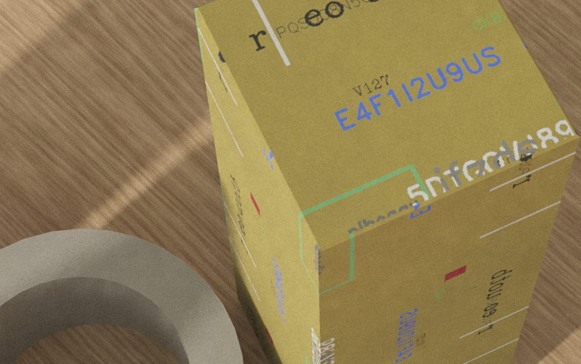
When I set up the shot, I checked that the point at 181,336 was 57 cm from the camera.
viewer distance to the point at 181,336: 57 cm
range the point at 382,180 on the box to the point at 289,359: 15.2 cm
